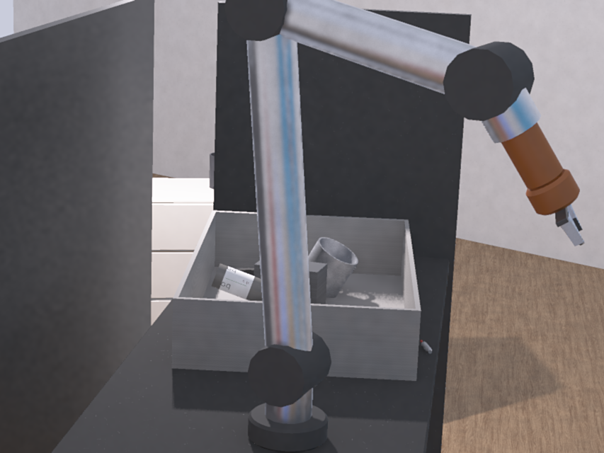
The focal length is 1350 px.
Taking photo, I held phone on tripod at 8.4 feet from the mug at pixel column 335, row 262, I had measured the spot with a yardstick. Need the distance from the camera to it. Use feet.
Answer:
From what you told me, 8.4 feet.
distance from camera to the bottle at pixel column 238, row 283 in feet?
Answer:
That's 7.8 feet.
